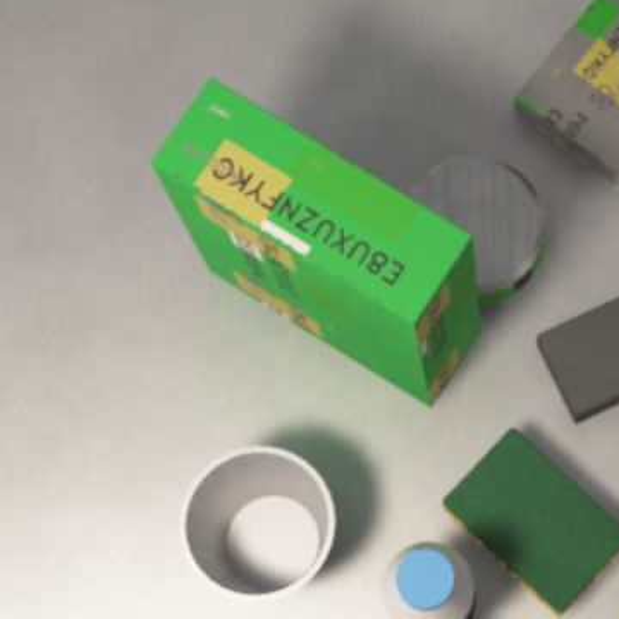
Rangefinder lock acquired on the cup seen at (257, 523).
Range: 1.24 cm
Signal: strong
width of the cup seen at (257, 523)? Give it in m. 0.08 m or so.
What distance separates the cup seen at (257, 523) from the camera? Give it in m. Roughly 1.24 m. The 1.24 cm figure must have the wrong number or unit.
